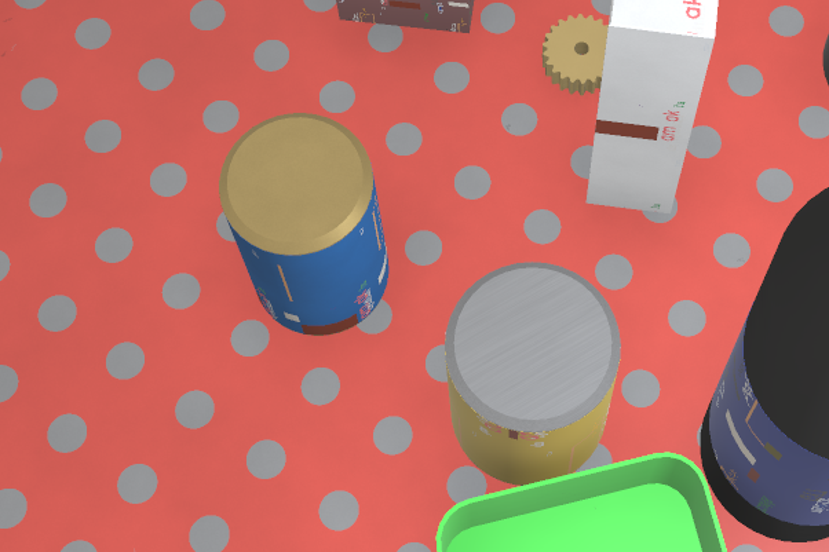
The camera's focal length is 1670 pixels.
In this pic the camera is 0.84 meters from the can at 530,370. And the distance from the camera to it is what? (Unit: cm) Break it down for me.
Distance ≈ 84.0 cm, as given
No estimate is needed, so the answer is 84.0 cm.
